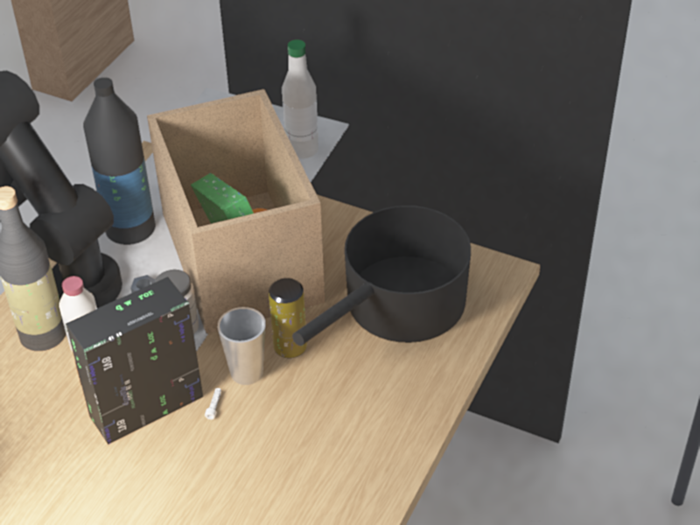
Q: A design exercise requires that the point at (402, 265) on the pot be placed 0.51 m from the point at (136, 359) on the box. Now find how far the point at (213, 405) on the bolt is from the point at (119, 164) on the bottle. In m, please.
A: 0.43 m
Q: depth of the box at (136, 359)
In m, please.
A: 1.82 m
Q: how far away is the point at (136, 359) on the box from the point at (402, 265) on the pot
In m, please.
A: 0.53 m
